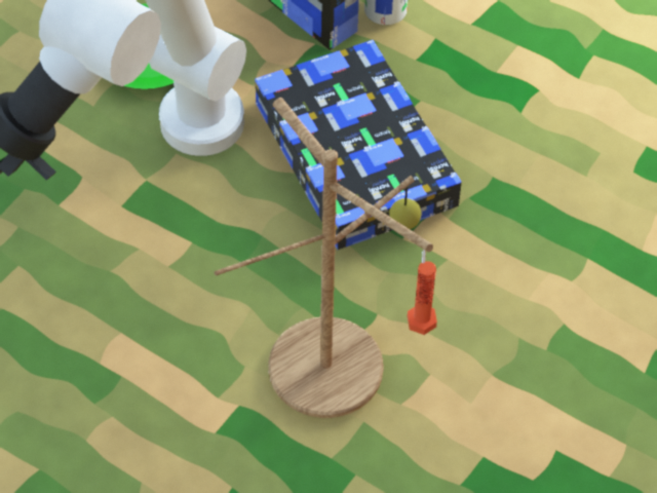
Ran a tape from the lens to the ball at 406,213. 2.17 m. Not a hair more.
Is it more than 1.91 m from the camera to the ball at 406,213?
yes
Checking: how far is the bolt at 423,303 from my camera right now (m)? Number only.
1.95
